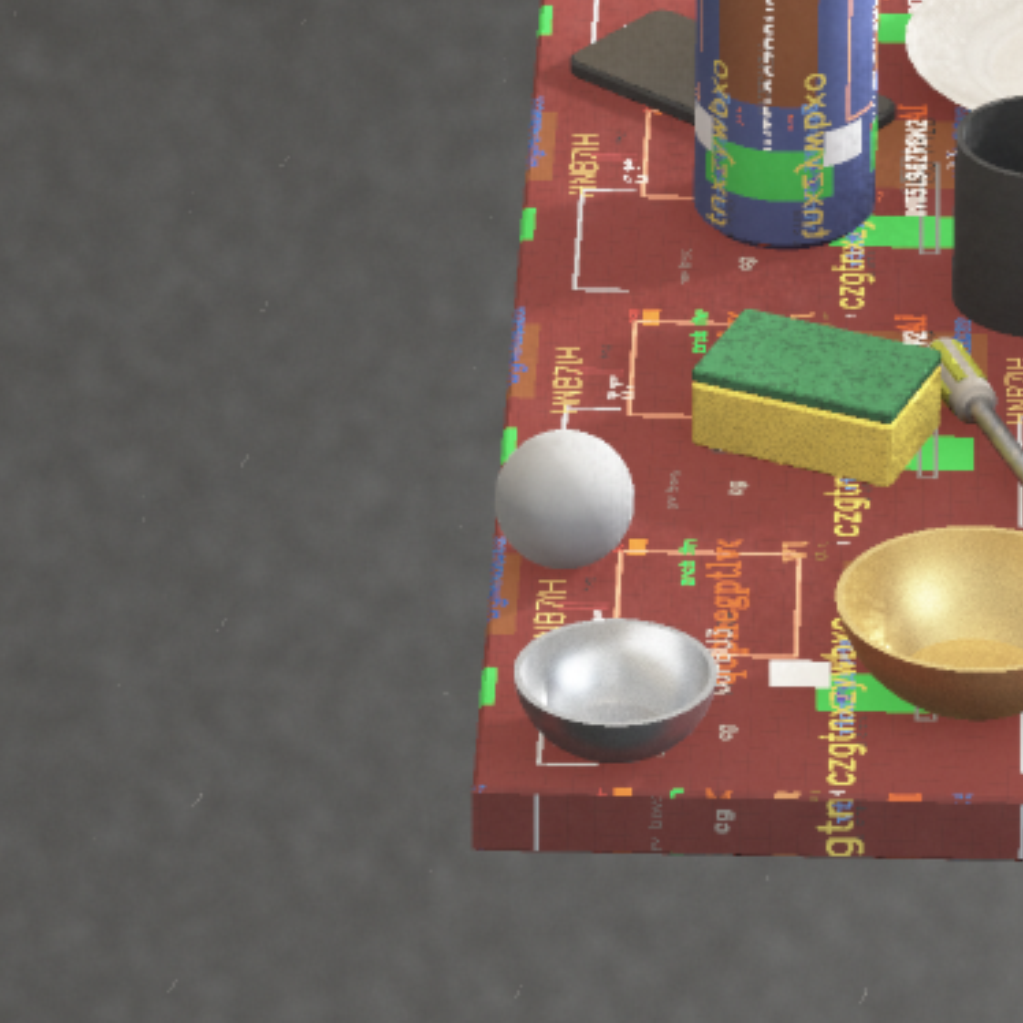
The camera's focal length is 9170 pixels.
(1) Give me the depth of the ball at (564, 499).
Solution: 3.7 meters
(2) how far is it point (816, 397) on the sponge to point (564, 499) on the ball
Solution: 0.14 meters
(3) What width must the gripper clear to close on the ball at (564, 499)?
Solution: 0.06 meters
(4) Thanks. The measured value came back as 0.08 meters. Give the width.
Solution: 0.08 meters
